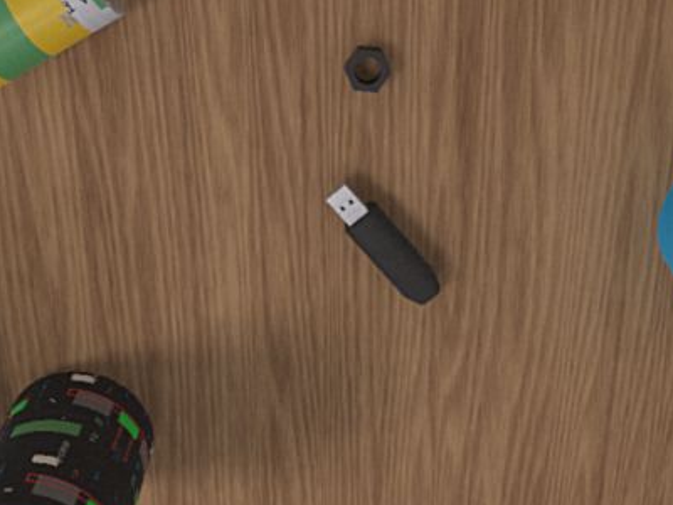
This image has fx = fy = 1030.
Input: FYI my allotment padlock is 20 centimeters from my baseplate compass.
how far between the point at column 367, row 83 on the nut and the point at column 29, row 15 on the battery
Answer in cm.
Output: 10.2
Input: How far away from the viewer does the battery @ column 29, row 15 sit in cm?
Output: 29.9
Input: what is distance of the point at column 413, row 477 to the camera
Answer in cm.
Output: 39
